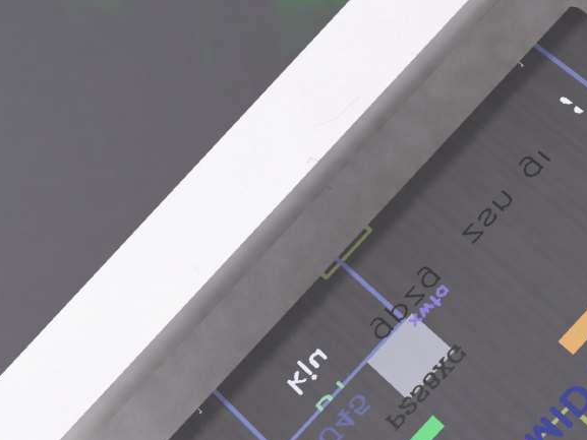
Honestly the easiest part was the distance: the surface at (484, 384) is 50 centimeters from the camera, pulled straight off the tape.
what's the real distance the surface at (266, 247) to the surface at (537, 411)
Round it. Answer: Going straight from the surface at (266, 247) to the surface at (537, 411) covers 9 centimeters.
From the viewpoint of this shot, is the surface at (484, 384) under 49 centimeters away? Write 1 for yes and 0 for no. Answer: 0
